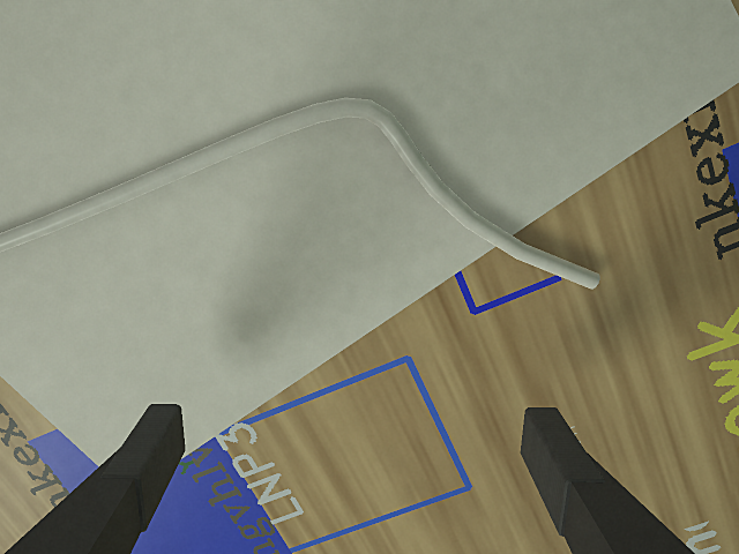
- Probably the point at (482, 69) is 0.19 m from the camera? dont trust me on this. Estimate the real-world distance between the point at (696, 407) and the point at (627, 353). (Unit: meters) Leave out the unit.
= 0.034
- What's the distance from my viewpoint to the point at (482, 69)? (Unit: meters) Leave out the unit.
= 0.153
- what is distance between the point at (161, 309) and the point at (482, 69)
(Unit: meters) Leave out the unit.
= 0.12
